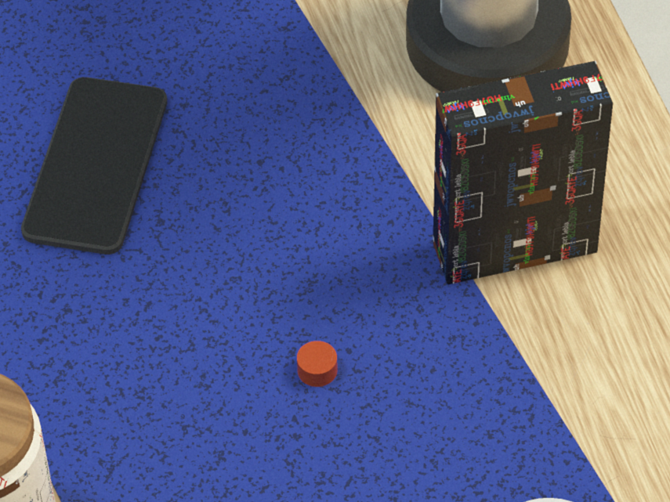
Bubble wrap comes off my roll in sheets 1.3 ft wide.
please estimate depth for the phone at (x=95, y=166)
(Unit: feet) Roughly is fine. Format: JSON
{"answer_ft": 6}

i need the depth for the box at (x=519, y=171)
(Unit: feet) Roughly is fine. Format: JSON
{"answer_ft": 5}

